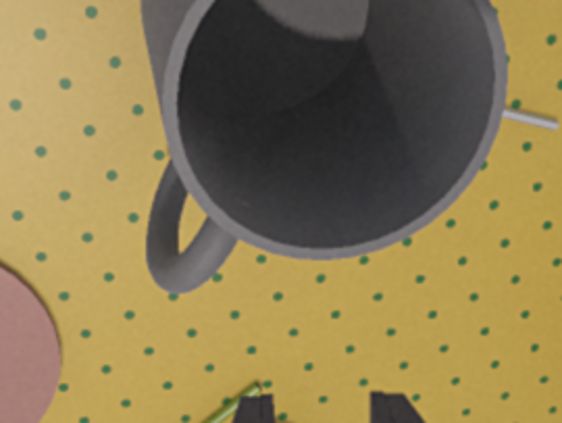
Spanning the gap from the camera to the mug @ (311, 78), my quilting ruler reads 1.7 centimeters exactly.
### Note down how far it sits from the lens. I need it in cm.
Roughly 30.2 centimeters. The 1.7 centimeters figure must have the wrong number or unit.

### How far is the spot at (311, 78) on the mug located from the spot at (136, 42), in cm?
5.9 centimeters.

